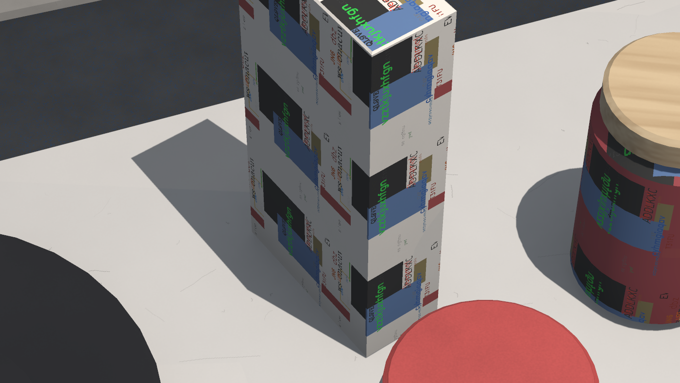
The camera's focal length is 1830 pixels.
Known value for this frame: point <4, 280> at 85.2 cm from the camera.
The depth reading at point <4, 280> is 85.2 cm.
